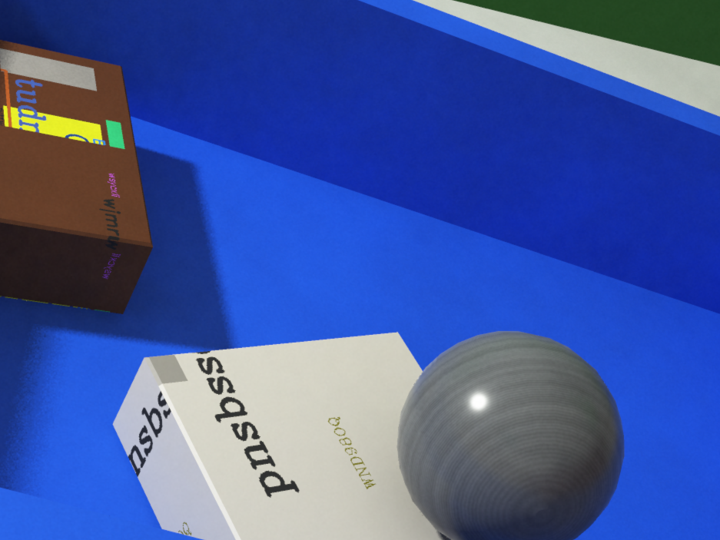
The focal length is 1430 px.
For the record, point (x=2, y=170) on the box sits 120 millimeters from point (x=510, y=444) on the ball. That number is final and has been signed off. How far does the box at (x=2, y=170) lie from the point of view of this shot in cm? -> 29 cm
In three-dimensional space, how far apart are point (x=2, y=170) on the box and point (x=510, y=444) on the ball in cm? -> 12 cm
